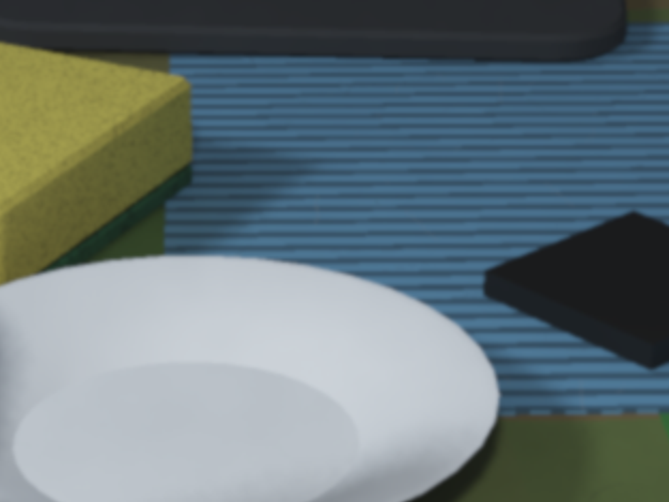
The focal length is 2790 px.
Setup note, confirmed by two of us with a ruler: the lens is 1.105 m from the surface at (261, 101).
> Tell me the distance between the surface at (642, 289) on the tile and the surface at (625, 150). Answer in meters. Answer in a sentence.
It comes to 0.143 m.
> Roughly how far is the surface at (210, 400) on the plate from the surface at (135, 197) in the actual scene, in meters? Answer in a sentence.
I get 0.146 m.
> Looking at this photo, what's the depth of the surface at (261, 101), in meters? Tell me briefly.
1.105 m.
